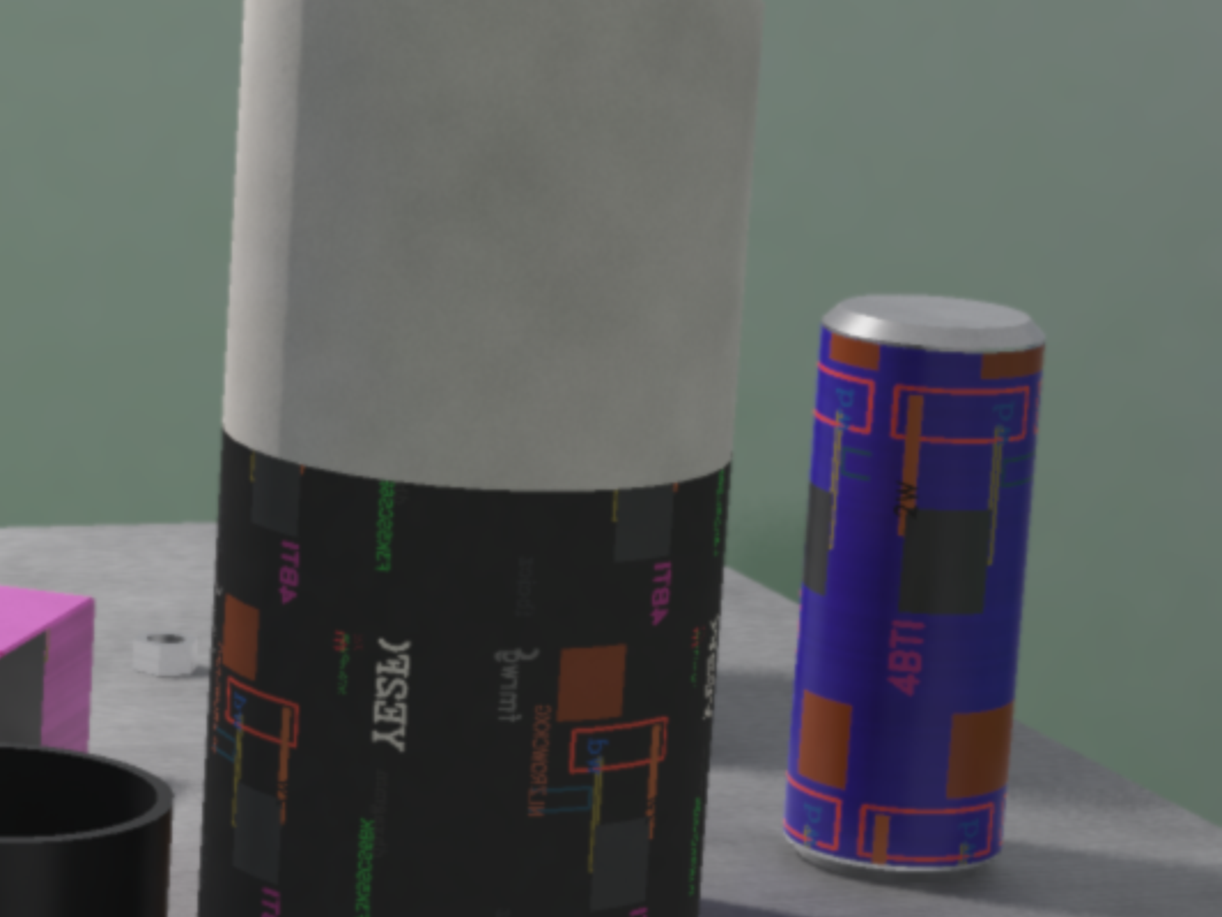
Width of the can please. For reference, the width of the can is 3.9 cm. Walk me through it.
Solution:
True span = 3.9 cm (from the question)
So the width is 3.9 cm.
